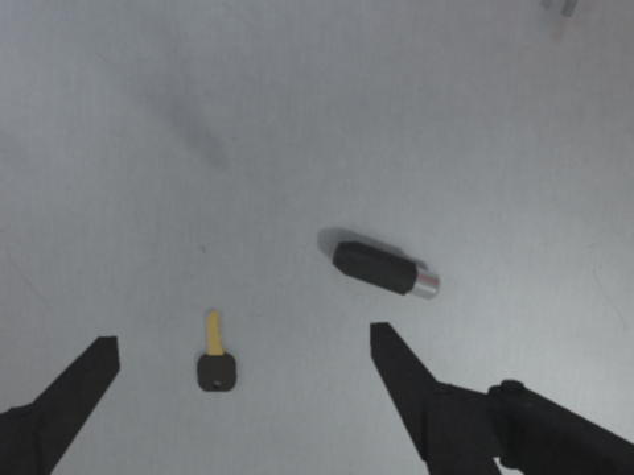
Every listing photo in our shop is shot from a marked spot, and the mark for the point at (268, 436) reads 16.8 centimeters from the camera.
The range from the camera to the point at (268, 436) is 16.8 centimeters.
